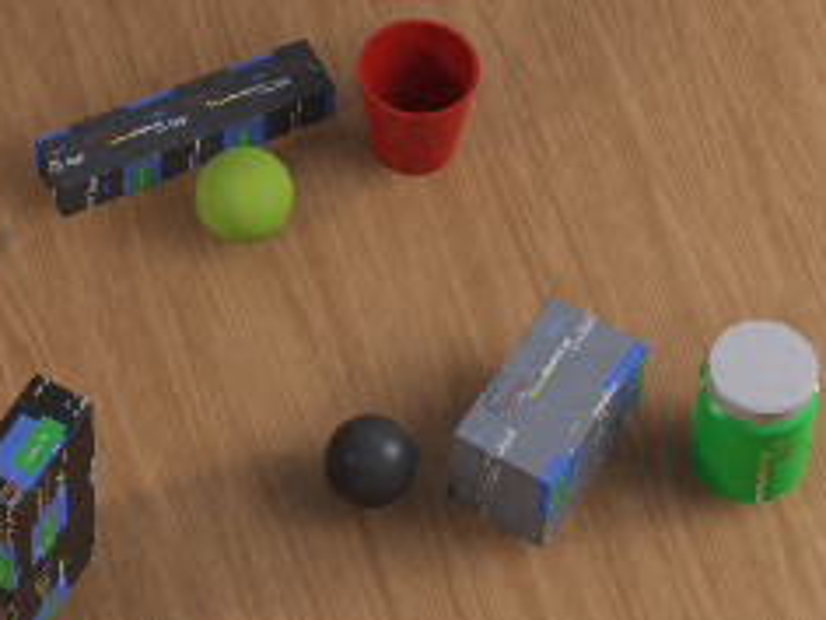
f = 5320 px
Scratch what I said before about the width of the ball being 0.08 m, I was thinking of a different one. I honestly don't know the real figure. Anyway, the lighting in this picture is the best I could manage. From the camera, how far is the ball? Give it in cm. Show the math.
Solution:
Real size ≈ 5.2 cm
Edges: (327, 460), (414, 460)
Apparent size = 414 − 327 = 87 px
Distance = focal length × real size / apparent size = 5320 × 5.2 / 87 = 318.0 cm
